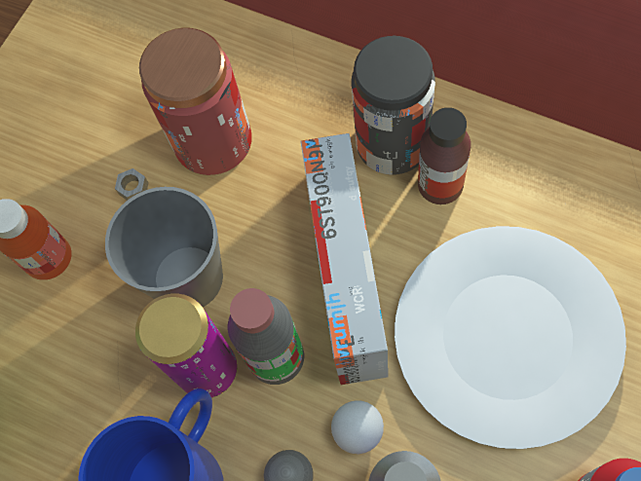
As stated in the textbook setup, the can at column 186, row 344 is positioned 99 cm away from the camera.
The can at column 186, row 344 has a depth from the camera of 99 cm.
